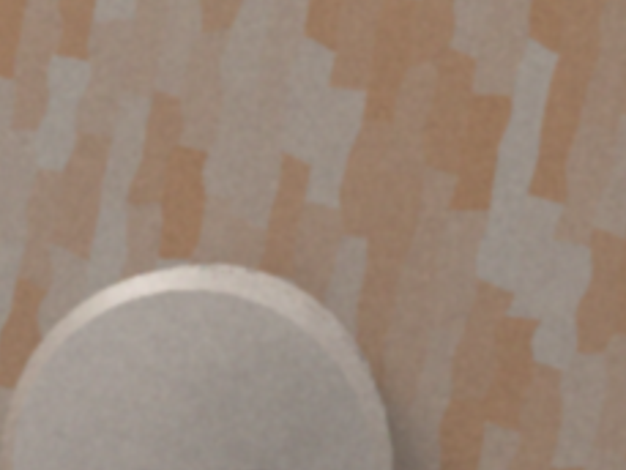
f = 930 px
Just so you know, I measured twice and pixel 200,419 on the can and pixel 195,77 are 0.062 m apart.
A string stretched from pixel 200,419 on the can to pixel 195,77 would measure 0.062 m.
